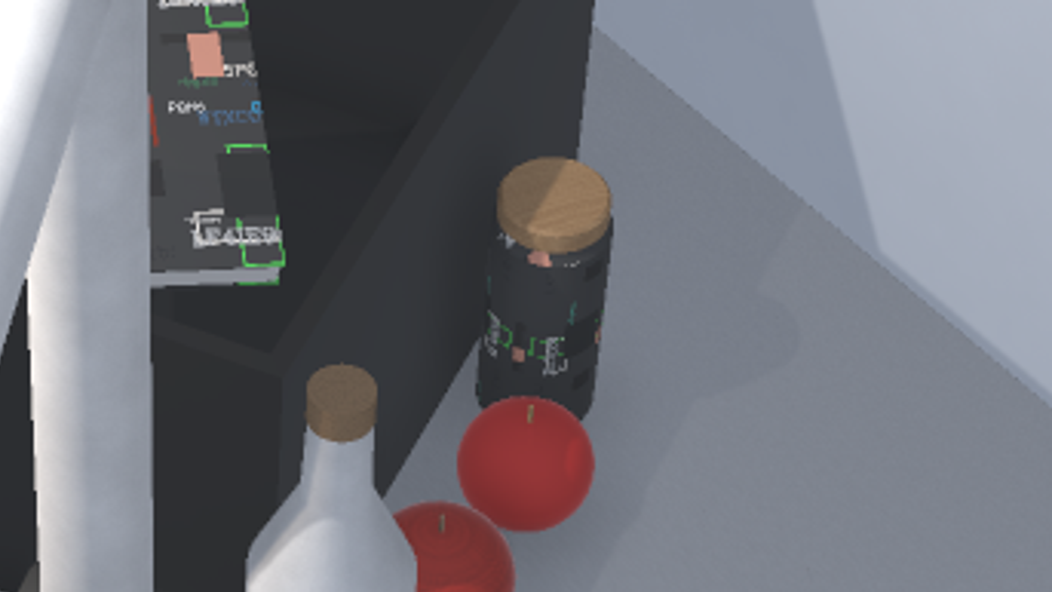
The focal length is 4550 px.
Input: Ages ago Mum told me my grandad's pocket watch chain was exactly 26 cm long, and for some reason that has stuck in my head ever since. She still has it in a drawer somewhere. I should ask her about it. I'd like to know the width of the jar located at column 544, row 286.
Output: 6 cm
